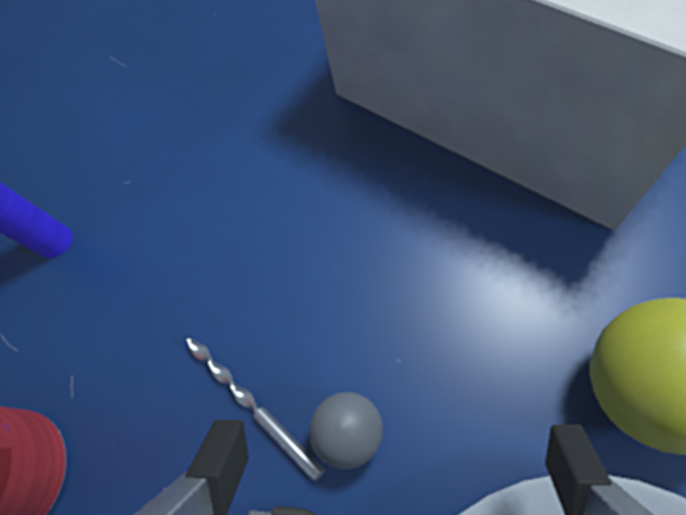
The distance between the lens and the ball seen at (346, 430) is 167mm.
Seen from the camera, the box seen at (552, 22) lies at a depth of 150mm.
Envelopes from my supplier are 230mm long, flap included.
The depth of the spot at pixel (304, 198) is 242mm.
